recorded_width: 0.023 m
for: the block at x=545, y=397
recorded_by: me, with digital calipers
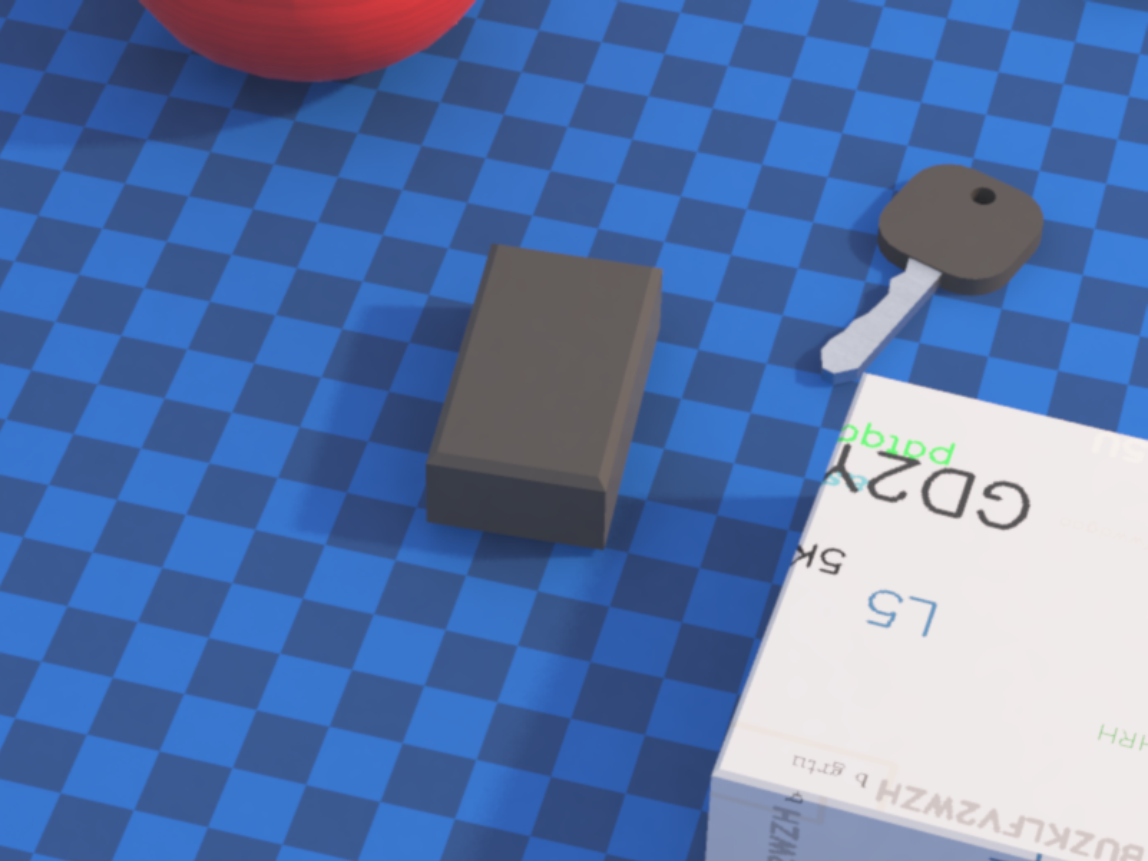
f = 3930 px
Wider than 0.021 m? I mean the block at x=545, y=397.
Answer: yep
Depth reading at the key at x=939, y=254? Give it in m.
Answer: 0.51 m
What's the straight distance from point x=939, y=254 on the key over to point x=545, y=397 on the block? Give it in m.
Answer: 0.063 m
